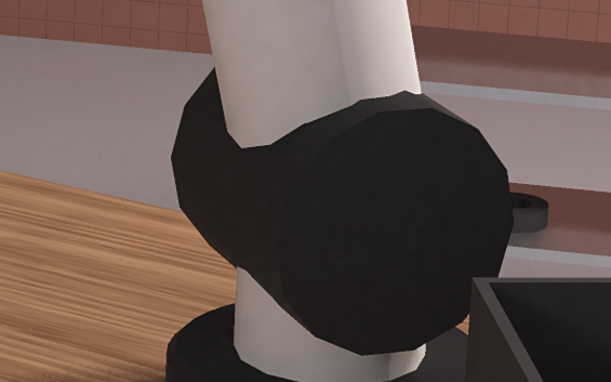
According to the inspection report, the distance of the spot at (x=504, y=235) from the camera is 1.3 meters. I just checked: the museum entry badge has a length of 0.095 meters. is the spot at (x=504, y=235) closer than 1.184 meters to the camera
Nope.
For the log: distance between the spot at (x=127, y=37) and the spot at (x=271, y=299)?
I get 3.302 meters.
